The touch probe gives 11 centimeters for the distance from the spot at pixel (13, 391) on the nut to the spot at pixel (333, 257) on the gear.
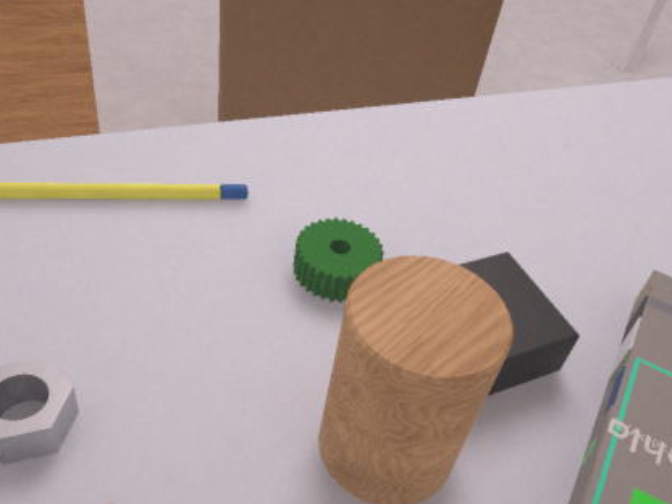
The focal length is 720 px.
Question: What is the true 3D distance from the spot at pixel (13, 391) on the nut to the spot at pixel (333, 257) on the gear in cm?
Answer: 11 centimetres.

